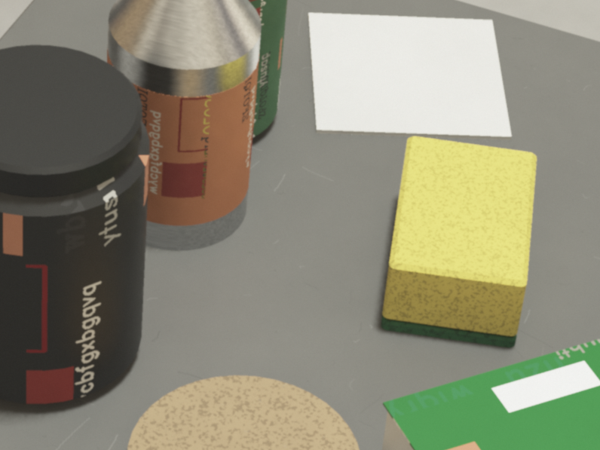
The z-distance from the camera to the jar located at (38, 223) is 905 mm.
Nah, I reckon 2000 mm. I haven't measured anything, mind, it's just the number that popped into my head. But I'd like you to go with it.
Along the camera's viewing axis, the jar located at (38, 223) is 905 mm out.
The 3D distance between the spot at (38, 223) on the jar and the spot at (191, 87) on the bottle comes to 120 mm.
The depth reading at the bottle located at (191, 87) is 995 mm.
